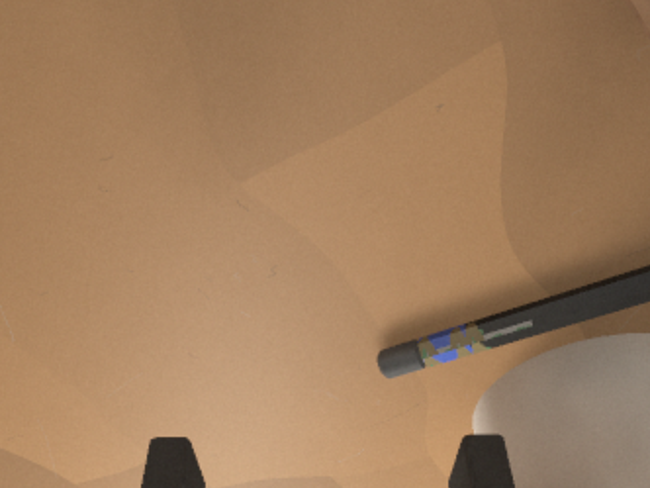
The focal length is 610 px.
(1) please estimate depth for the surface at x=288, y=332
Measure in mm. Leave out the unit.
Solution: 153
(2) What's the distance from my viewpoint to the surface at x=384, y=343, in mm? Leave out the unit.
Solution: 156
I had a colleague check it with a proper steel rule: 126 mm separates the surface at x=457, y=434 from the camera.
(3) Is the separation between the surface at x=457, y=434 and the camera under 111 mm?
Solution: no
